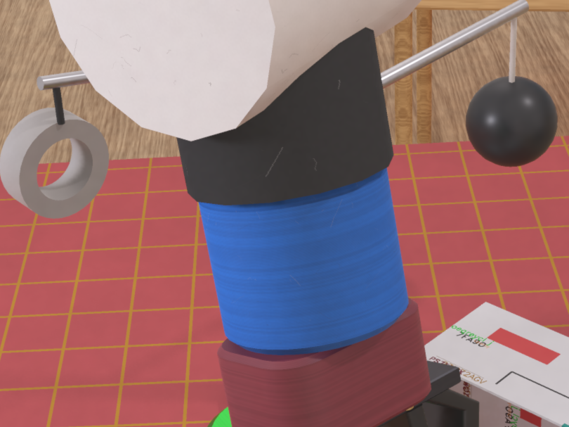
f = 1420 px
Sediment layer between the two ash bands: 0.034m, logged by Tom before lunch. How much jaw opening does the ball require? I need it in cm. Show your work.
Distance: about 88.1 cm
Edge pixels: (466, 121), (557, 121)
Apparent size = 557 - 466 = 91 px
True size = distance * apparent size / focal length = 88.1 * 91 / 1420 = 5.6 cm
